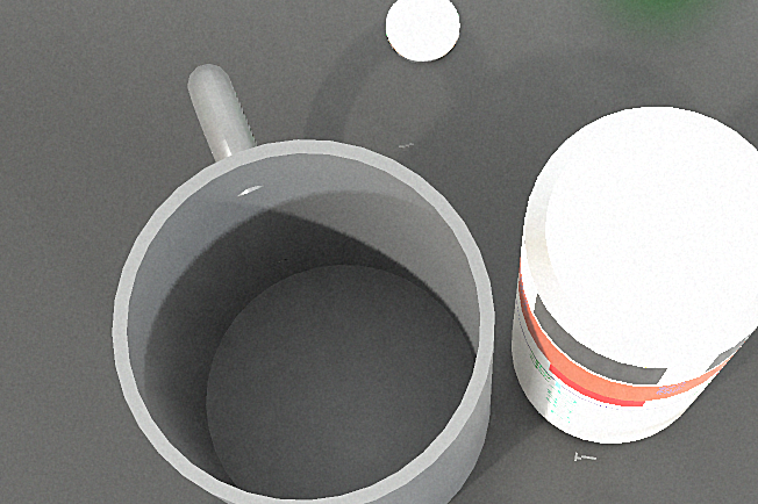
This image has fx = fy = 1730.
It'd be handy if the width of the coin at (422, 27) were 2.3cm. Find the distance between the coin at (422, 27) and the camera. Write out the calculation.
Physical size ≈ 2.1 cm
Opposite edges: (397, 53), (449, 1)
Size in the image = sqrt((449 - 397)^2 + (53 - 1)^2) = 74 px
Depth = focal length * physical size / size in the image = 1730 * 2.1 / 74 = 49.1 cm
